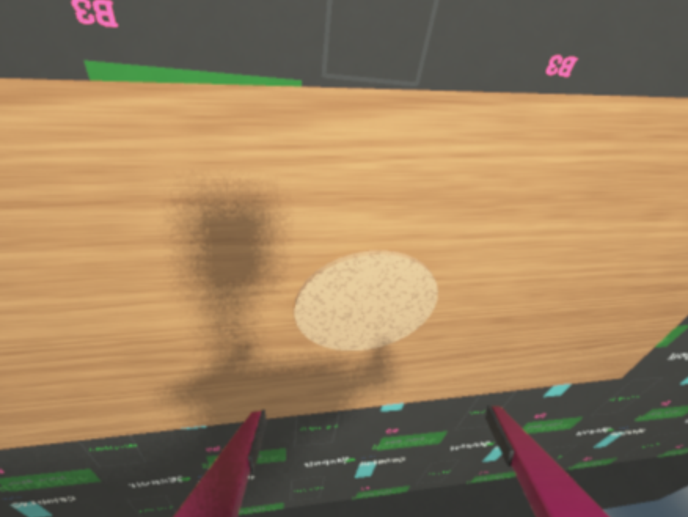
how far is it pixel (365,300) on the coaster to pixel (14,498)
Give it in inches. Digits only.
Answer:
17.6
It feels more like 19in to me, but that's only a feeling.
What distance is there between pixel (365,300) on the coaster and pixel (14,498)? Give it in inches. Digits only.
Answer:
17.6
